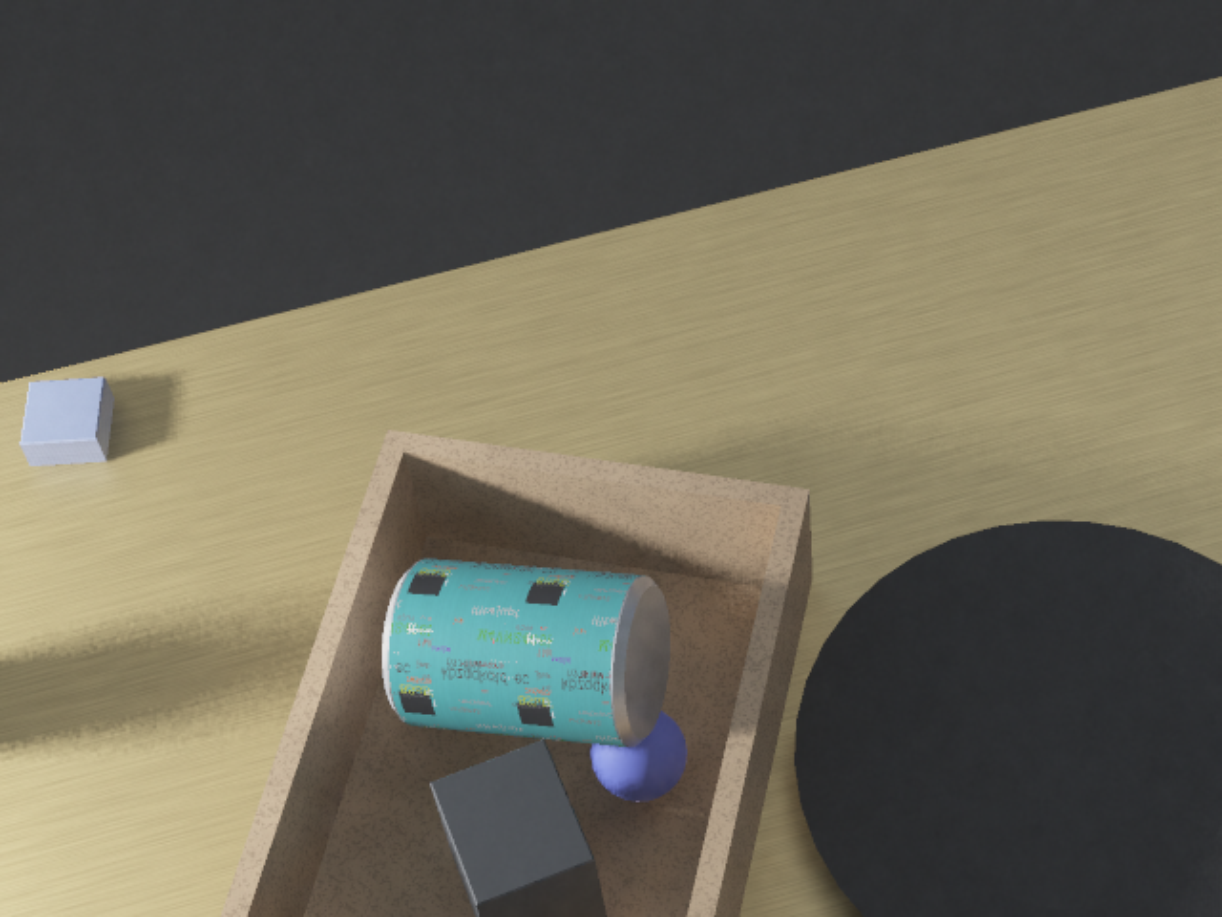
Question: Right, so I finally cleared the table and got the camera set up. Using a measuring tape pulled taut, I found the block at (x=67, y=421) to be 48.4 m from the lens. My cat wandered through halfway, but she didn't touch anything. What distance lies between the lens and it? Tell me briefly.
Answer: About 48.4 inches, going by the photo. Is 48.4 m a typo?

